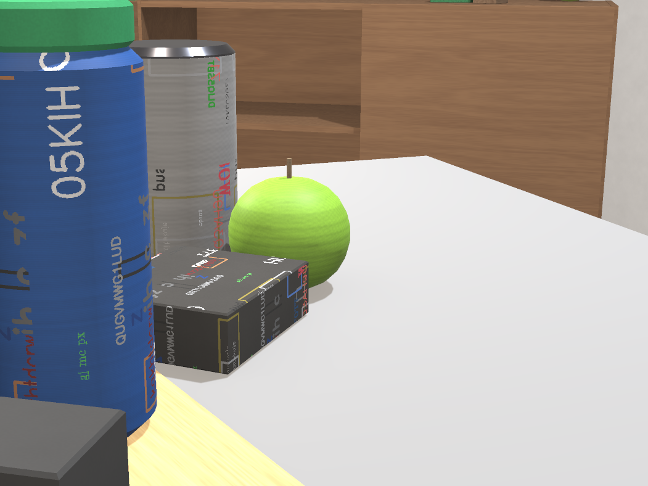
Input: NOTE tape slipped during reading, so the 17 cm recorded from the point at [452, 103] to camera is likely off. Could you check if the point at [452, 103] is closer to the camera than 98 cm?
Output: no
